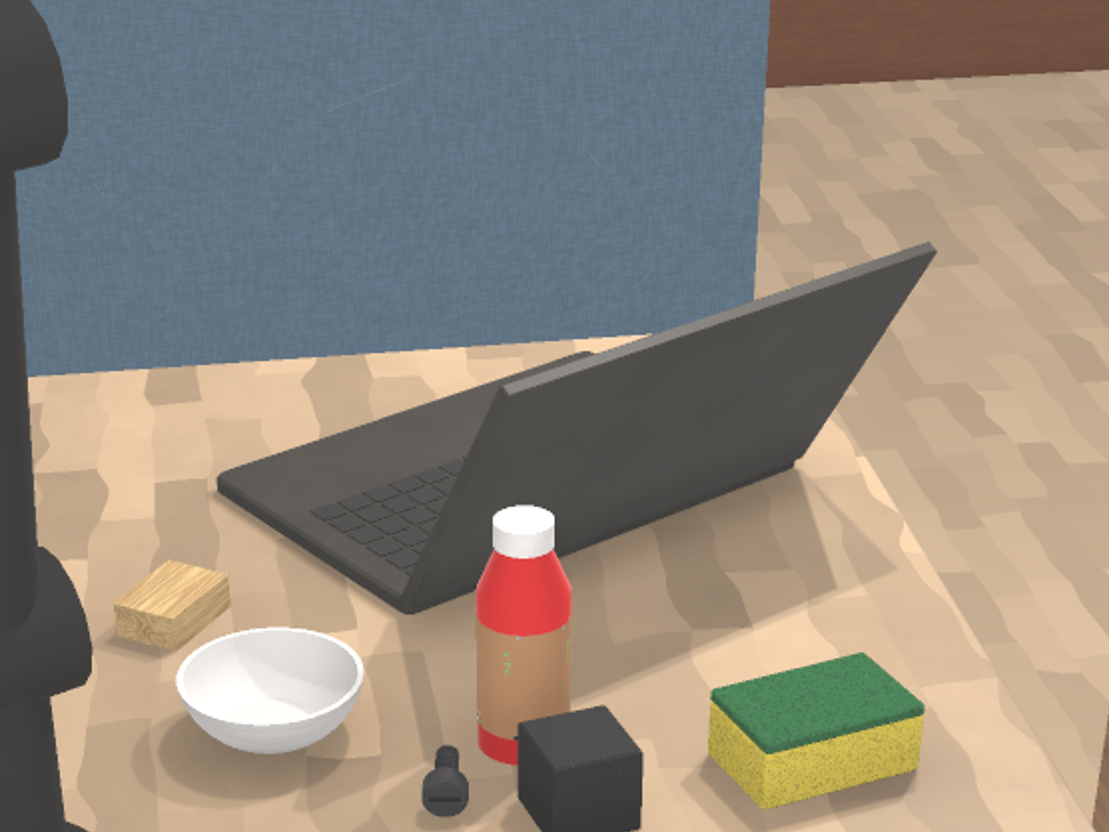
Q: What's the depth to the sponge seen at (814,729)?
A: Around 112.9 centimeters
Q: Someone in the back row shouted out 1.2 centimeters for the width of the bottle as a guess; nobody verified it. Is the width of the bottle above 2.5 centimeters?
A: Yes
